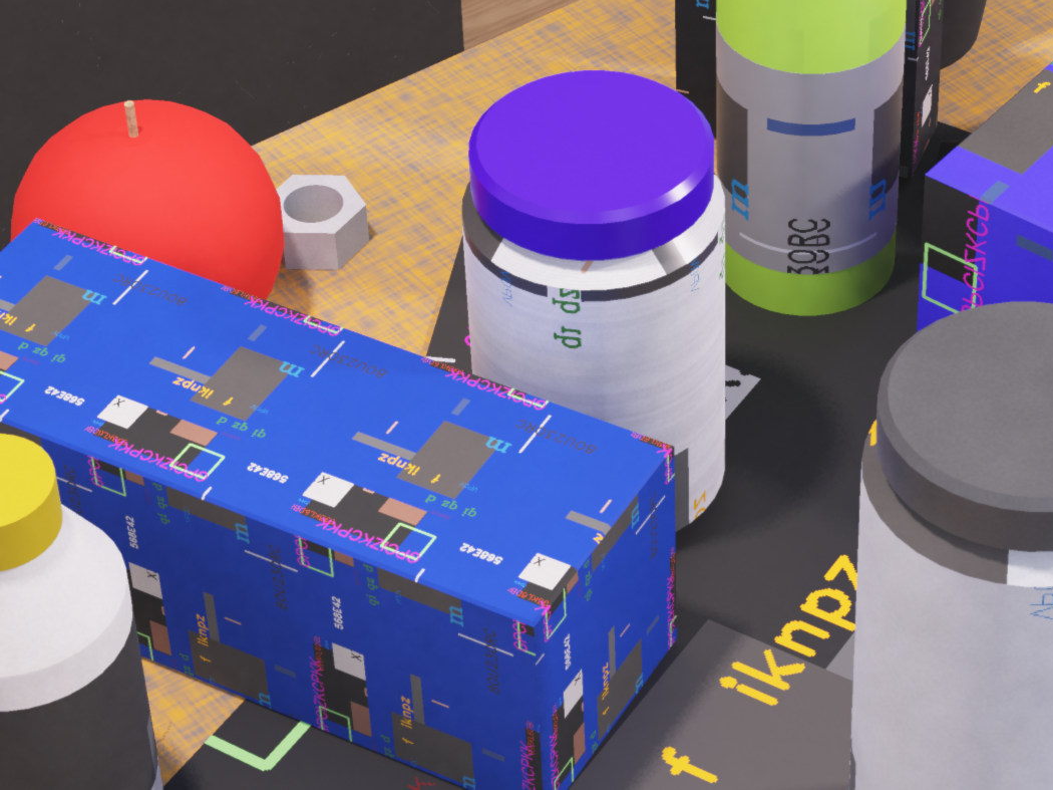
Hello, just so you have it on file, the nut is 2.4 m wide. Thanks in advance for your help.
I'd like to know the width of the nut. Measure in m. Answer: It looks closer to 0.023 m, so I'd double-check that 2.4 m.
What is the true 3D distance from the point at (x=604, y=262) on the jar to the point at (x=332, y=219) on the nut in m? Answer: 0.167 m
